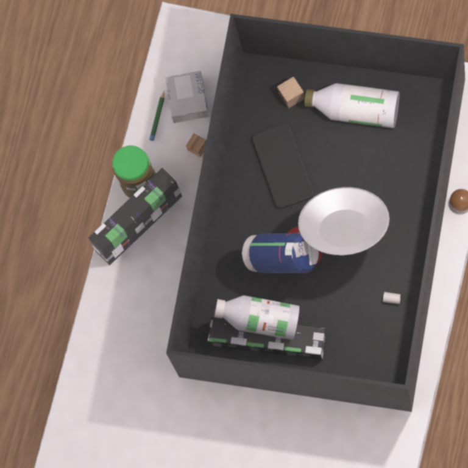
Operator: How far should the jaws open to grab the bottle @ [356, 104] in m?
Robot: 0.06
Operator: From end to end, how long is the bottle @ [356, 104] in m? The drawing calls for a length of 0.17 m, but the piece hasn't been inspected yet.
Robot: 0.16
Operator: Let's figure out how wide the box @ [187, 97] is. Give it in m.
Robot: 0.06
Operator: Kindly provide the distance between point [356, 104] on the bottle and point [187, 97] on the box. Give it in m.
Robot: 0.3
